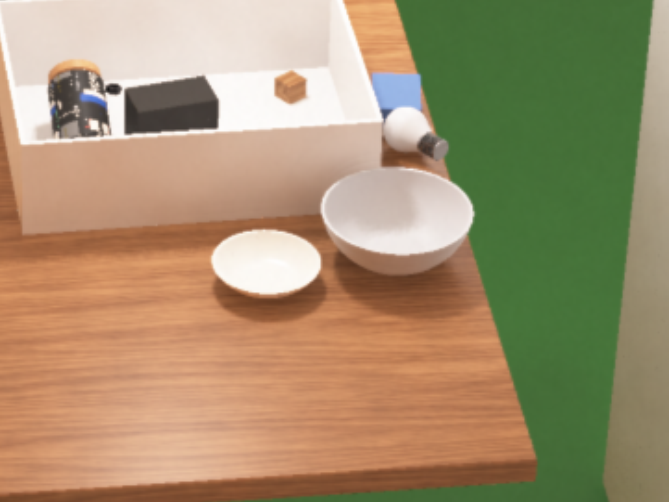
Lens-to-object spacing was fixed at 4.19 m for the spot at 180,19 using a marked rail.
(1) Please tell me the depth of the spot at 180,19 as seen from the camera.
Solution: The depth at the spot at 180,19 is 4.19 m.
